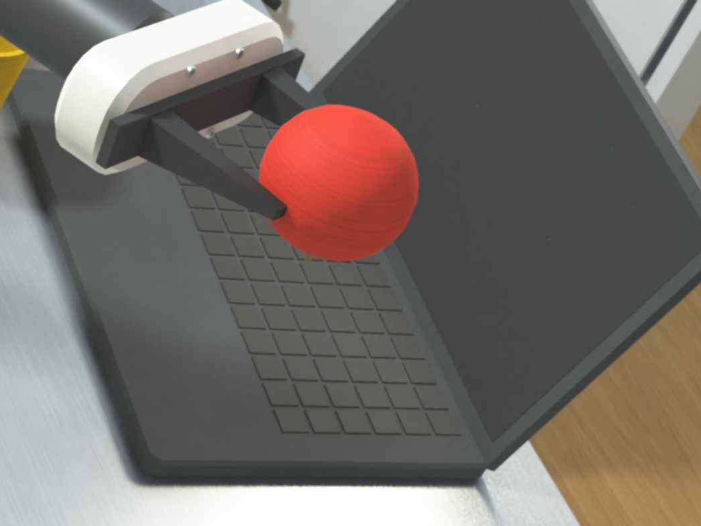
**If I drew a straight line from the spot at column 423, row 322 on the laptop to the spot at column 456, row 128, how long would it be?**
approx. 0.12 m

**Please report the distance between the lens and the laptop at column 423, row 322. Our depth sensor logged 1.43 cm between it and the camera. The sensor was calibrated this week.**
I think there's been a mix-up: it looks like 1.43 m, not 1.43 cm.

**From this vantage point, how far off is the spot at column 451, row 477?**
approx. 1.36 m

